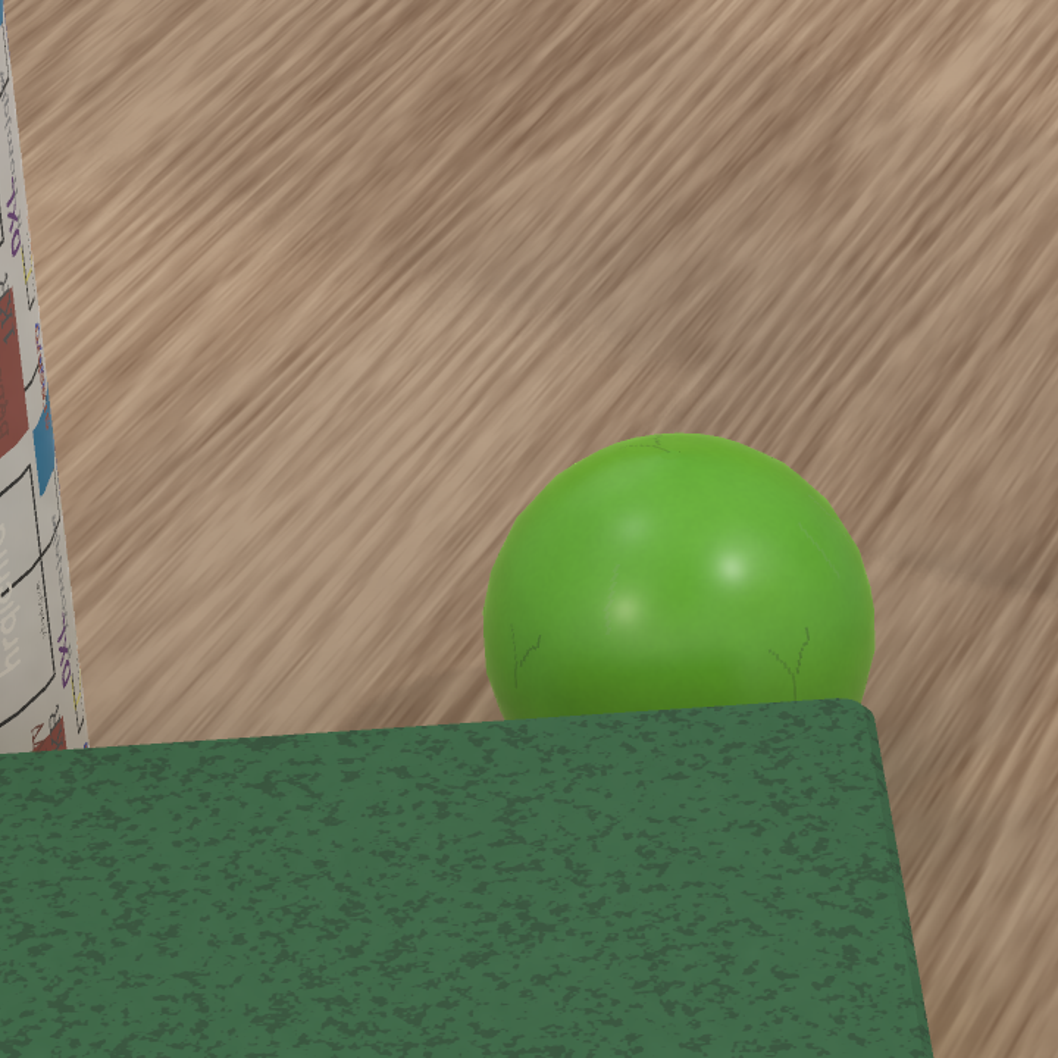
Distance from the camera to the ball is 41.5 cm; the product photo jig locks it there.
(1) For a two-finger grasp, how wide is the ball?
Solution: 3.1 cm wide.
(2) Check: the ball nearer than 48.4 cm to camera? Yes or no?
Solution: Yes.
